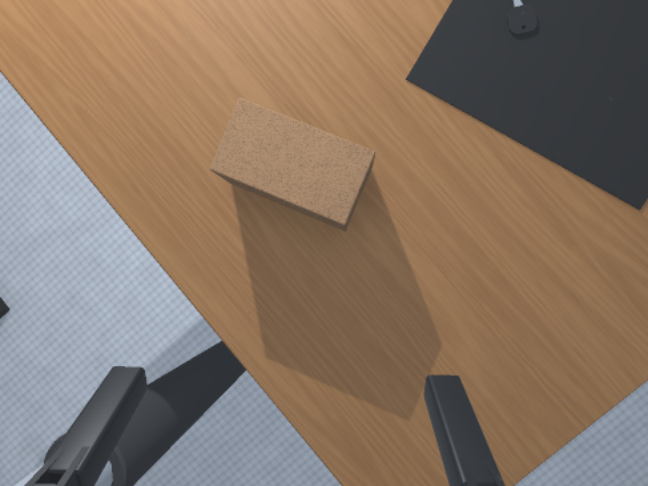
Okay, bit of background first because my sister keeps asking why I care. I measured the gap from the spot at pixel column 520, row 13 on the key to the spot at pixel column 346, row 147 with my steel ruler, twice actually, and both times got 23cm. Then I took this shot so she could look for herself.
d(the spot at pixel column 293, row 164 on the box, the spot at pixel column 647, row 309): 36.3cm
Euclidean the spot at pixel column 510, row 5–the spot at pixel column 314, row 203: 28.1cm
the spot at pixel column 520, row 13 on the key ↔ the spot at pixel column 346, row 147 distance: 23cm
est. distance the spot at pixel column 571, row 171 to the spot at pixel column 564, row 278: 10.4cm
